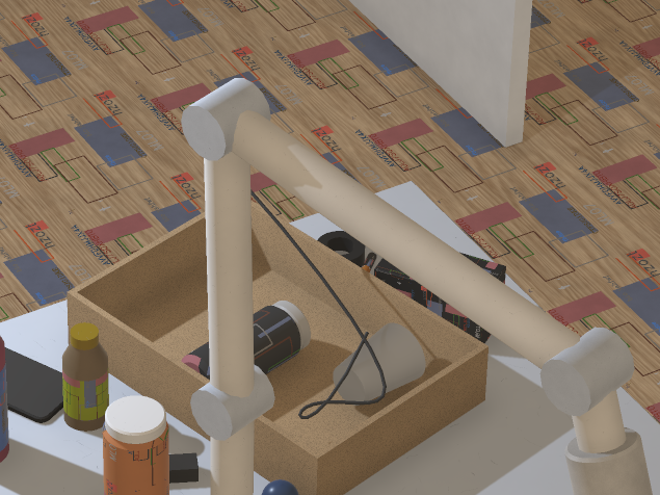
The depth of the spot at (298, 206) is 539 cm.
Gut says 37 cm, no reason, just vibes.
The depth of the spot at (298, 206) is 539 cm.
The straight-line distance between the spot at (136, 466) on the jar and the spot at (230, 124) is 45 cm.
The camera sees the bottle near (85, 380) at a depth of 370 cm.
